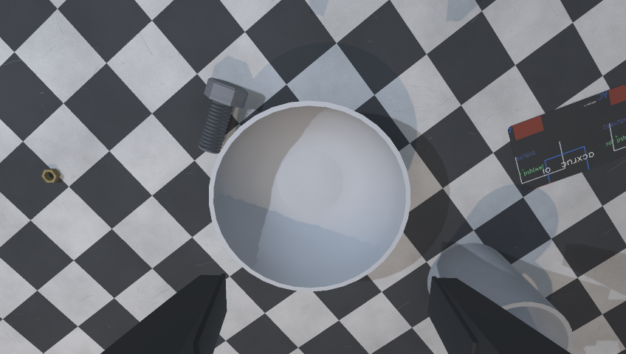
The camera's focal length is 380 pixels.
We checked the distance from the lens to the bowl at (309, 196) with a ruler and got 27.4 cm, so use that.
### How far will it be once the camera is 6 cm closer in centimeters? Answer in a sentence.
That would be 21.4 cm.

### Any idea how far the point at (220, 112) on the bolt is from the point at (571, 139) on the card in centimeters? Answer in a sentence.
A straight line from the point at (220, 112) on the bolt to the point at (571, 139) on the card would be 24.3 cm long.

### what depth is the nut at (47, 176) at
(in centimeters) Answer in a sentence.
The camera sees the nut at (47, 176) at a depth of 27.2 cm.

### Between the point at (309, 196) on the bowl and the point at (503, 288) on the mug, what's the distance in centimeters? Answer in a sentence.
Taking depth into account, the point at (309, 196) on the bowl and the point at (503, 288) on the mug are 13.7 cm apart.

